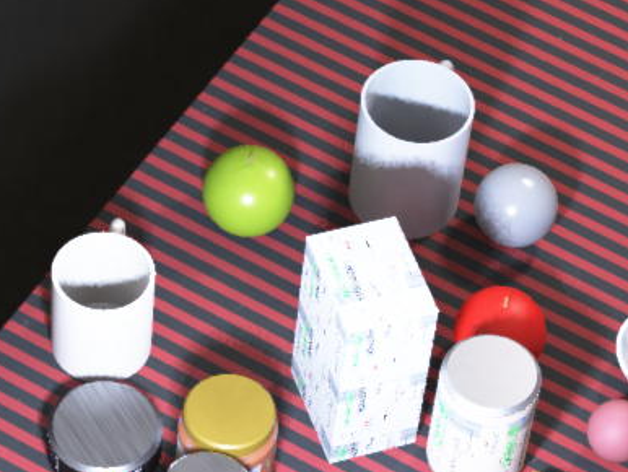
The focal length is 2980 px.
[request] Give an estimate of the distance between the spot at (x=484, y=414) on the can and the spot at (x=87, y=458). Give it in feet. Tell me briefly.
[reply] 1 foot
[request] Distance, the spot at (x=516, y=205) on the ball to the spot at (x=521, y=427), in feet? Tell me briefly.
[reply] ~0.7 feet
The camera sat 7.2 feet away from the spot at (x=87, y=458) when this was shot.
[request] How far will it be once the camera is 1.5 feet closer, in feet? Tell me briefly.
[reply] That comes to 5.7 feet.
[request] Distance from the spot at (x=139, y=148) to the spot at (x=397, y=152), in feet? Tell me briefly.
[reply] 2.7 feet
